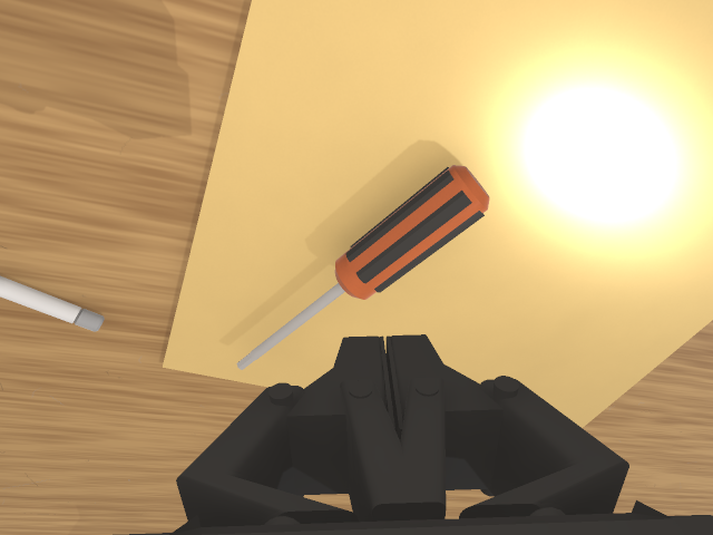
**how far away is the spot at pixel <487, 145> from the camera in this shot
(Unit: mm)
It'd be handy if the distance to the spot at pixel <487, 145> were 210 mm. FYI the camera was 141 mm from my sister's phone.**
162 mm

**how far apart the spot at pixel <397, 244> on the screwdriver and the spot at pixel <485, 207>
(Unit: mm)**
33 mm

